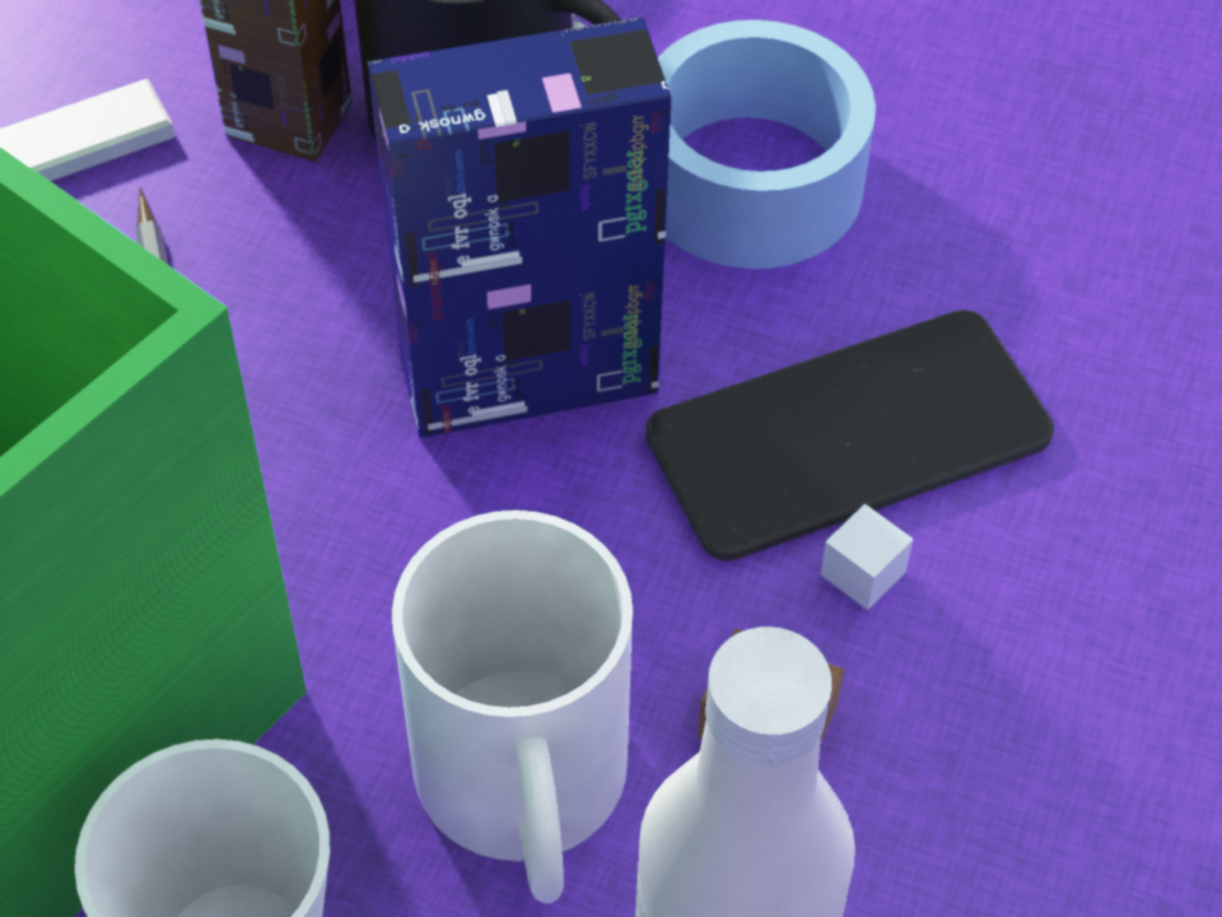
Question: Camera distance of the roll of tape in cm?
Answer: 95.3

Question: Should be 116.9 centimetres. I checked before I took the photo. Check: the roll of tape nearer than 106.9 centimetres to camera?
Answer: No

